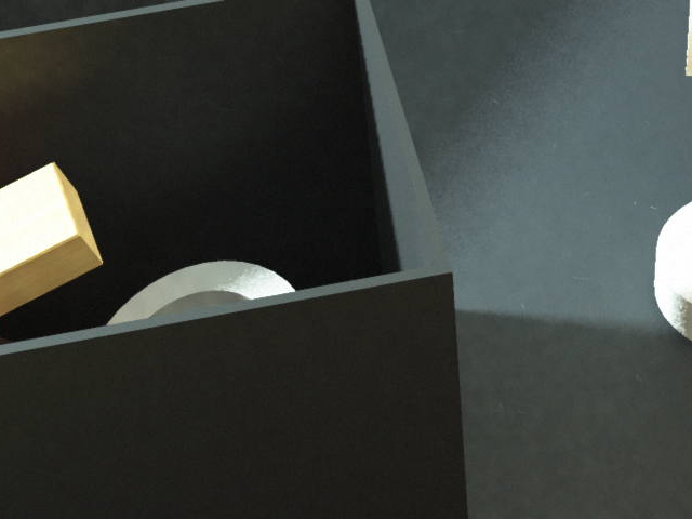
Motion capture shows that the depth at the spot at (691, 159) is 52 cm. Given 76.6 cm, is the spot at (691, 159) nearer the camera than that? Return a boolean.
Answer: True
